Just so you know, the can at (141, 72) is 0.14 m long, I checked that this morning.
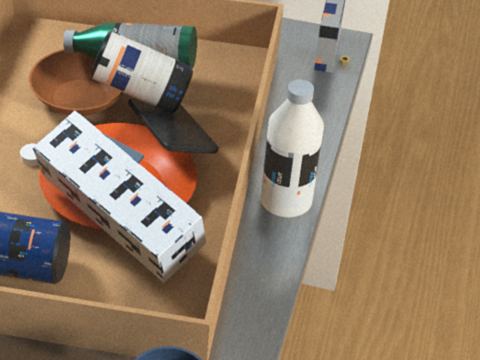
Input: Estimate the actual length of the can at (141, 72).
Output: 0.14 m
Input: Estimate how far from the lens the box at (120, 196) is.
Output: 1.58 m
